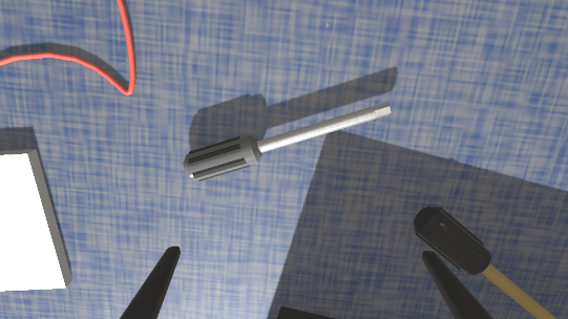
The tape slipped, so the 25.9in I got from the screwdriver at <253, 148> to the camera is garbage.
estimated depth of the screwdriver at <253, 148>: 9.8in
